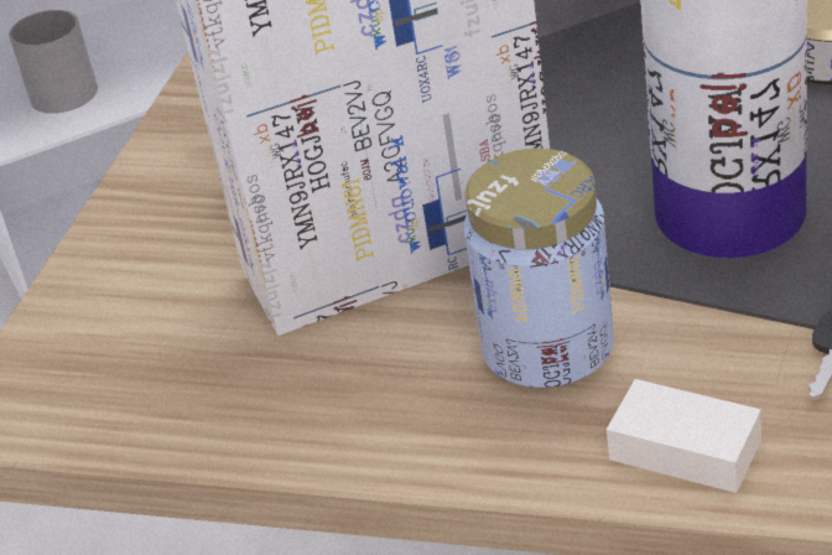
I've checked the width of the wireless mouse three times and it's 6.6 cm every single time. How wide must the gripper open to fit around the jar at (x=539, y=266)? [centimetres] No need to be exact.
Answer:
About 6 cm.
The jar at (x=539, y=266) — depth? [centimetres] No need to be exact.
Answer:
About 73 cm.
